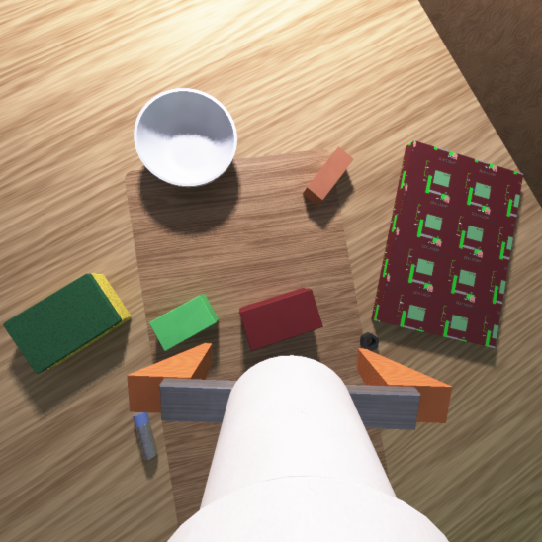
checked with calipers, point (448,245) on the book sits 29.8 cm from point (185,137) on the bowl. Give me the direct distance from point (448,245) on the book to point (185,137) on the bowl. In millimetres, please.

298 mm

